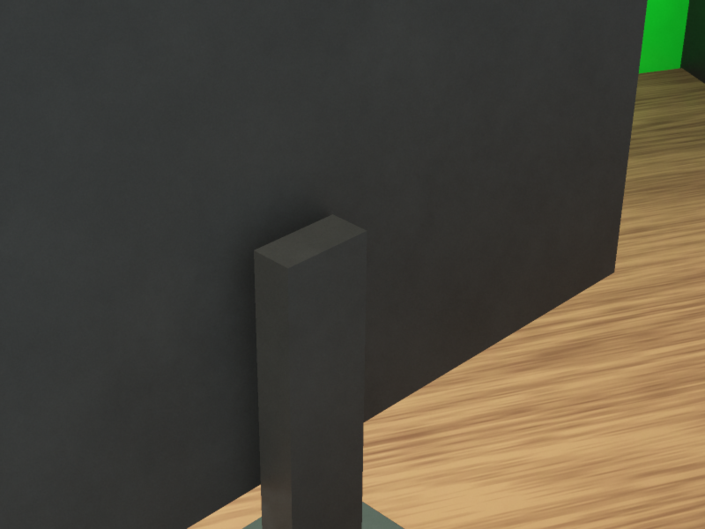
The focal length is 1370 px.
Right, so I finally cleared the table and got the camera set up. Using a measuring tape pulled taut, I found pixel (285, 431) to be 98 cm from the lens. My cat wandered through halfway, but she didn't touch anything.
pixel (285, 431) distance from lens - 98 cm
